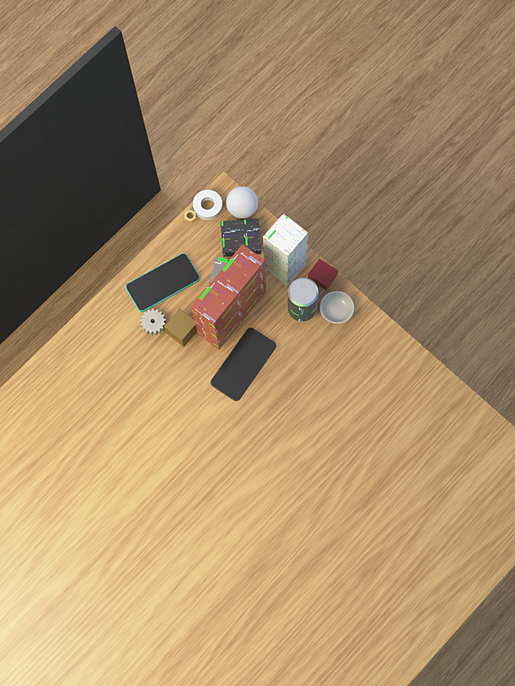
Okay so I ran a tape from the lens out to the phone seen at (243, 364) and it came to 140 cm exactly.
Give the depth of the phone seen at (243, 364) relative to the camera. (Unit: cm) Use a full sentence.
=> Measured from the camera, the phone seen at (243, 364) is 140 cm away.
